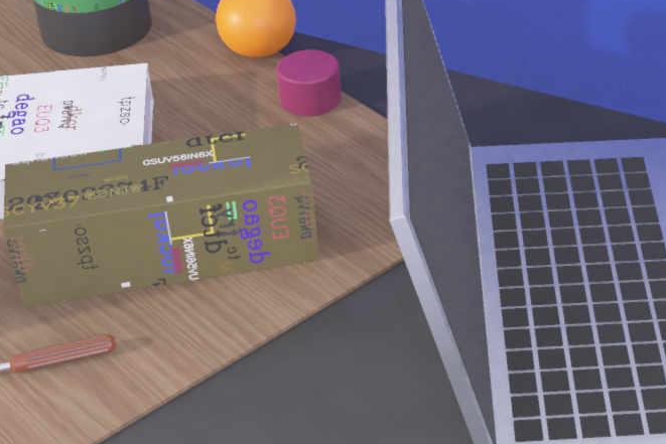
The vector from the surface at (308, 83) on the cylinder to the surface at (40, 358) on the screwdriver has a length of 30 cm.
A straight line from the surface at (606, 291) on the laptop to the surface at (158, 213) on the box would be 28.3 cm long.
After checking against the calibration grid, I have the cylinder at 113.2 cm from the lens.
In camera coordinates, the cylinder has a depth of 113.2 cm.
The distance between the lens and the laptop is 97.3 cm.
